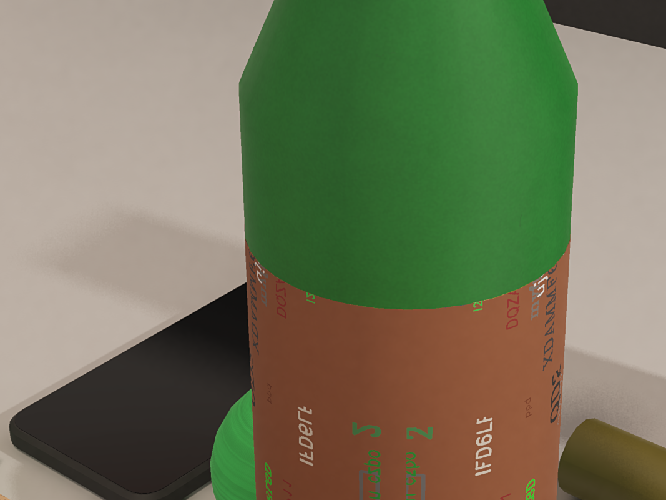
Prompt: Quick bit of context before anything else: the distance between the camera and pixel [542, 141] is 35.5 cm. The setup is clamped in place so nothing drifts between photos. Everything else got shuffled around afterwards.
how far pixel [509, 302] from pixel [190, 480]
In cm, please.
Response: around 18.5 cm

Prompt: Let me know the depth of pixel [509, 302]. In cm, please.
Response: around 36.7 cm

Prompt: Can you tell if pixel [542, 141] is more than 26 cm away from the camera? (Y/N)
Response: Y

